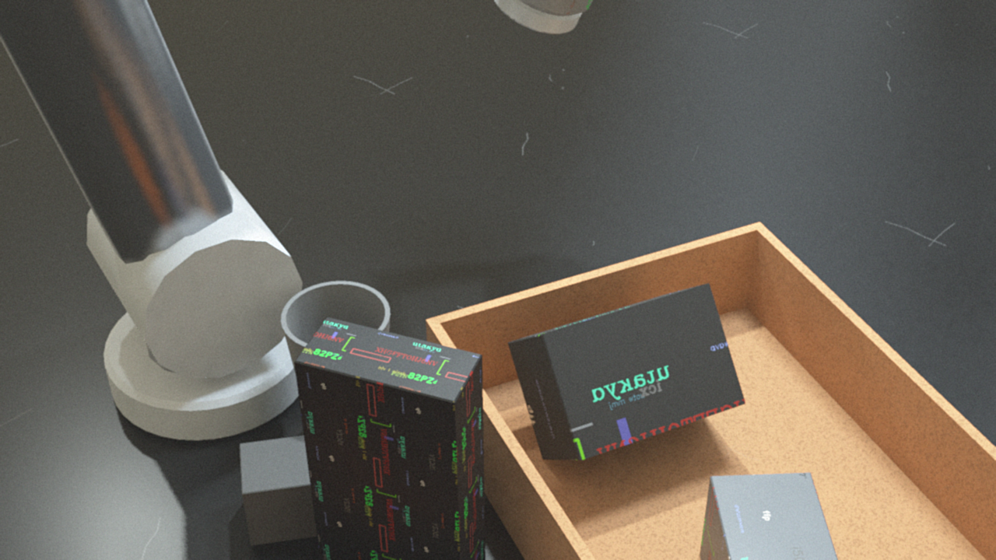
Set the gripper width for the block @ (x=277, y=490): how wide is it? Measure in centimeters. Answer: 4 cm
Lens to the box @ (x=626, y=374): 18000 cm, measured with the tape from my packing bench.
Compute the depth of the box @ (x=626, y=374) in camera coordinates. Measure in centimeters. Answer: I think there's been a mix-up: it looks like 83.2 cm, not 18000 cm.
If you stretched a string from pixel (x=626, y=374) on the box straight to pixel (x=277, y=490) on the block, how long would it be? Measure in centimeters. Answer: 22.5 cm
